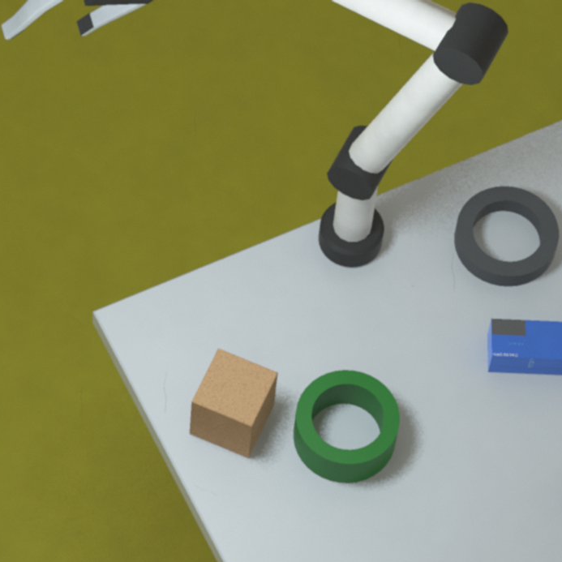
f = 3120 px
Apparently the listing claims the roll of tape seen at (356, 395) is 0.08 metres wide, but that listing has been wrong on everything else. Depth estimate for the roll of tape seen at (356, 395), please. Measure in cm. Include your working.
True span ≈ 10.7 cm
Endpoints: (295, 416), (396, 436)
Span in the image = √((396 - 295)² + (436 - 416)²) = 103 px
Distance from the camera = focal length · true span / span in the image = 3120 · 10.7 / 103 = 324.1 cm
